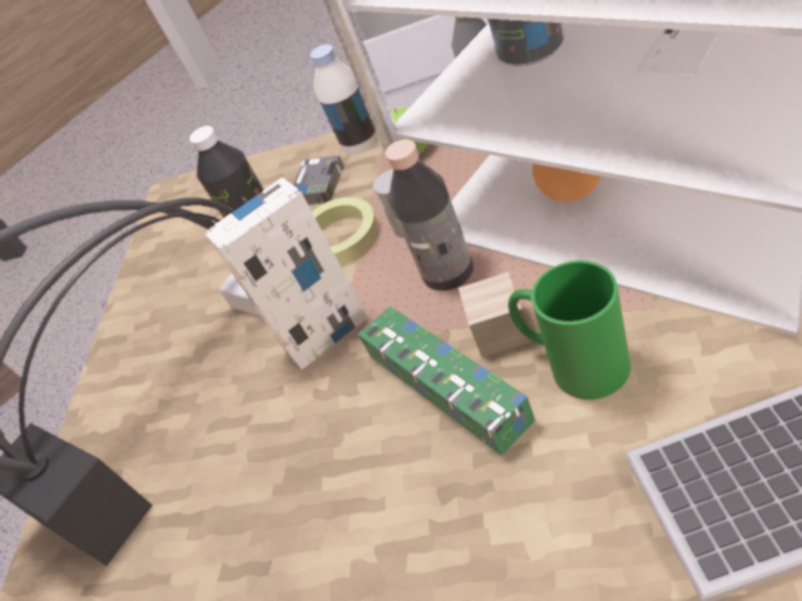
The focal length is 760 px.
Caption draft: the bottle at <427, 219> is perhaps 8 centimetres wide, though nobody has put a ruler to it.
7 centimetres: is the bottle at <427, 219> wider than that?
nope
